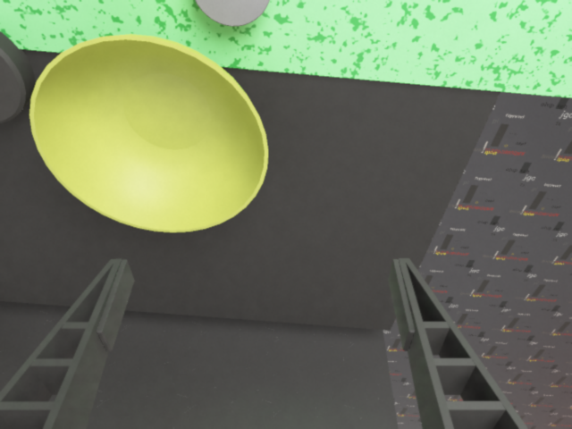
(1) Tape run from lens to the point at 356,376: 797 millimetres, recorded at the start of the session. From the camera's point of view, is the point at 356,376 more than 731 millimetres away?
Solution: Yes
